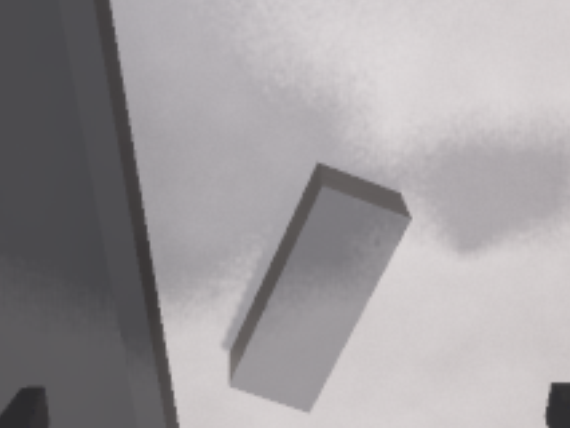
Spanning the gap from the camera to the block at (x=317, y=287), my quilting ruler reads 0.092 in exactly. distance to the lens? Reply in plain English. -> About 7.5 in, going by the photo. Is 0.092 in a typo?
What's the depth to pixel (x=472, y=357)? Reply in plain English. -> Approximately 8.5 in.
